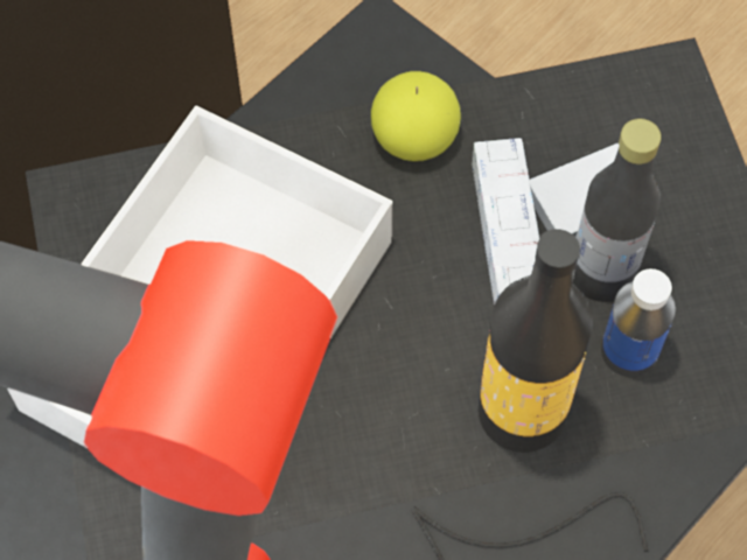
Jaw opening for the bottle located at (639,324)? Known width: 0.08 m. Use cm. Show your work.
Actual span ~ 8.0 cm, as given
So the width is 8.0 cm.
